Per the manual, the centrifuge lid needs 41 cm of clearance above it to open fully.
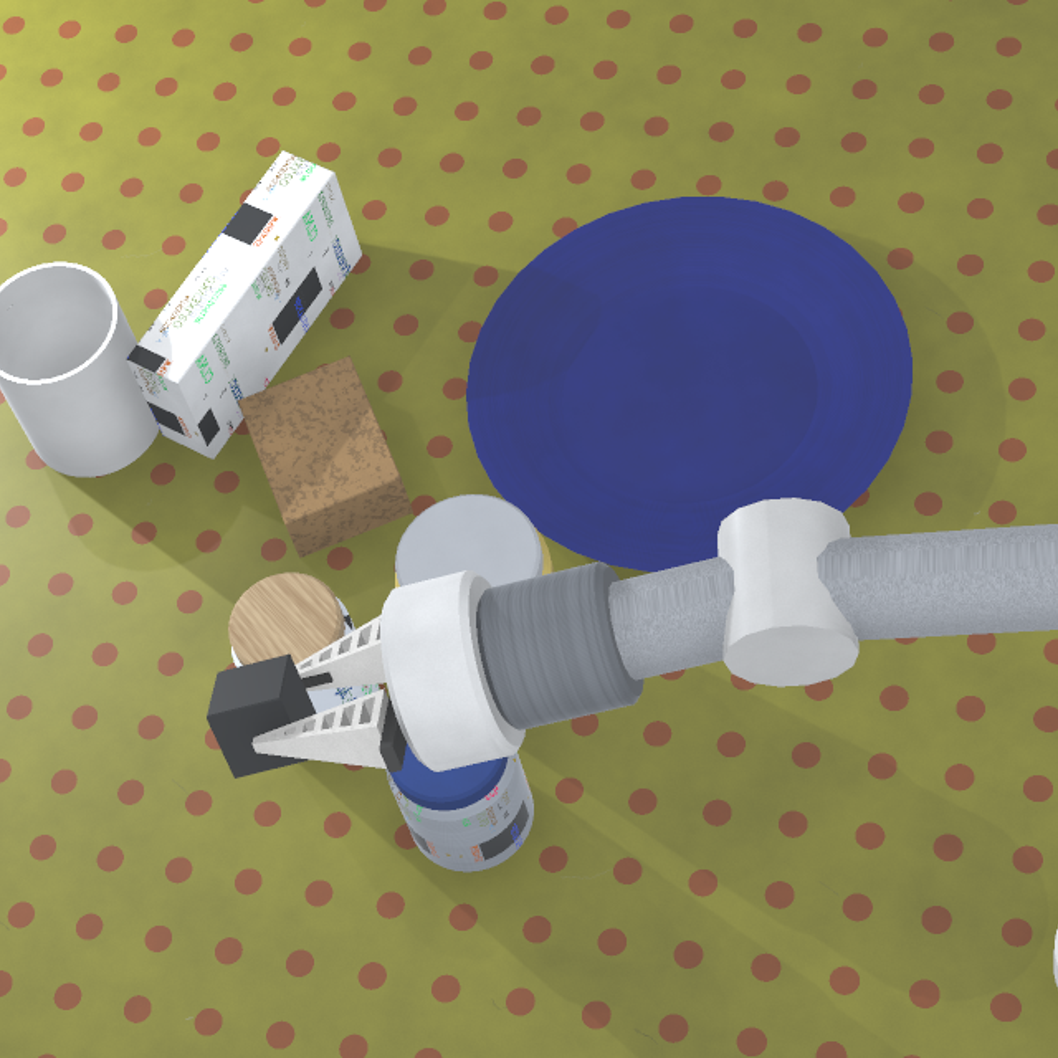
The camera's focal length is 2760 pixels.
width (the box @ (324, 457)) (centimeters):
7.3
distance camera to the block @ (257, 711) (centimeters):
117.5
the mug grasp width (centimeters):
8.4
